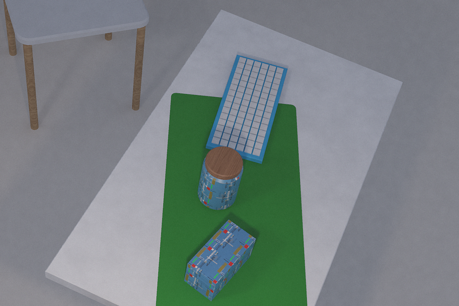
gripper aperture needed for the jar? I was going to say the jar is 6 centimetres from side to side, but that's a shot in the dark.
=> ~8 centimetres
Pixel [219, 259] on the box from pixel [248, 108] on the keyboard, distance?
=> ~45 centimetres
